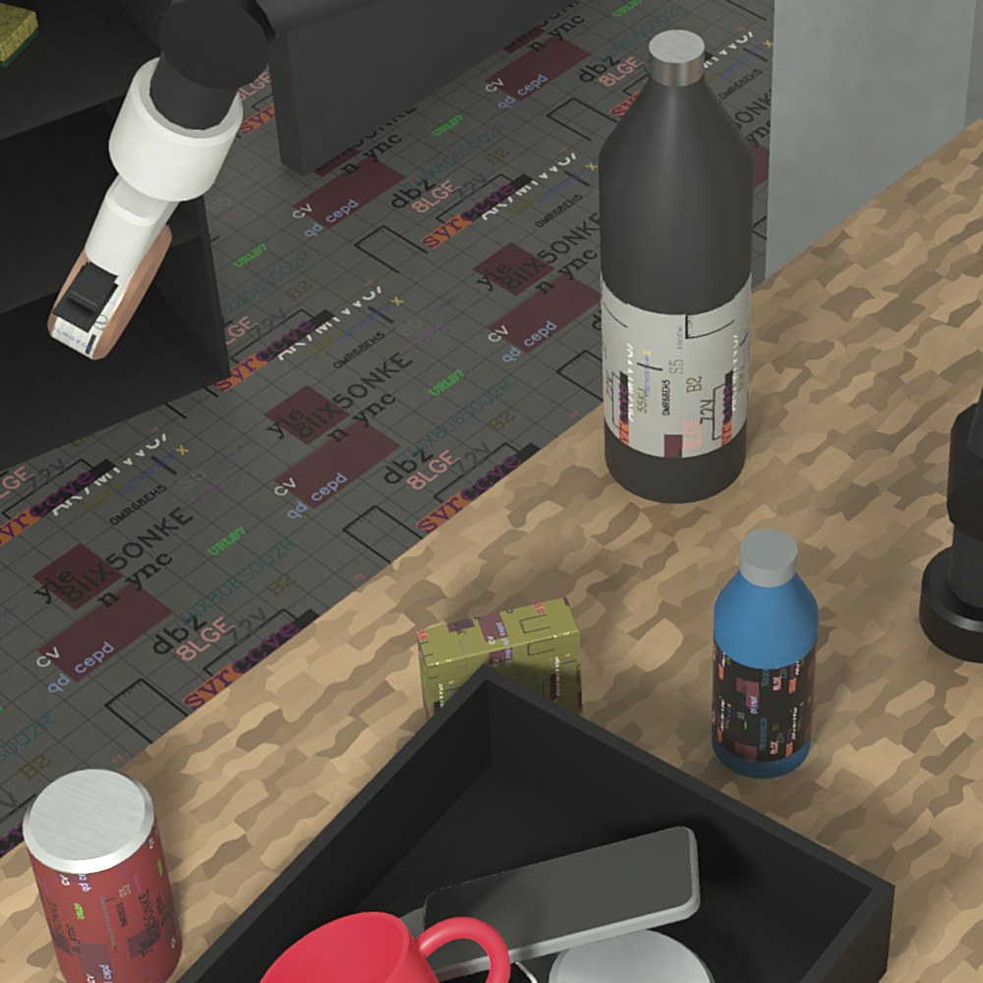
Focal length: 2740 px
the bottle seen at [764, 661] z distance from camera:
145 cm
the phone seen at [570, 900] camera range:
138 cm
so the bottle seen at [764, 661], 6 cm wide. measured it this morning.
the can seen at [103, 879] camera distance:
148 cm
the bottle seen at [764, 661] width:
6 cm
